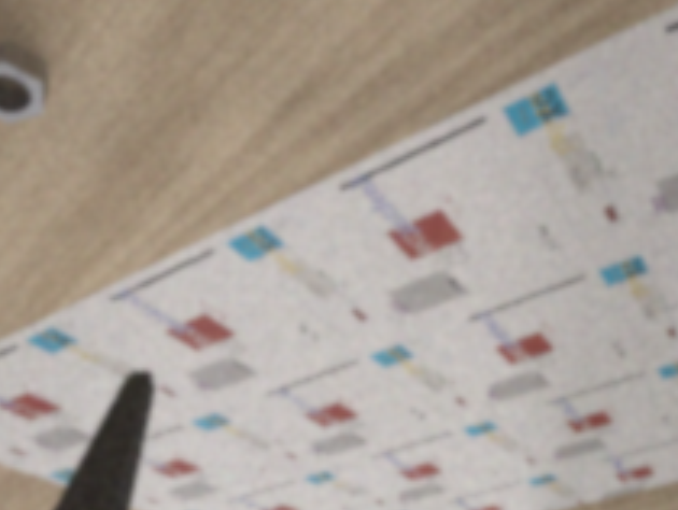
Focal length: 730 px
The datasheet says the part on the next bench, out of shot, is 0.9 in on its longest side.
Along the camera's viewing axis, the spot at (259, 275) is 5.7 in out.
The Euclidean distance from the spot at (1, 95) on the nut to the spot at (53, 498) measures 6.7 in.
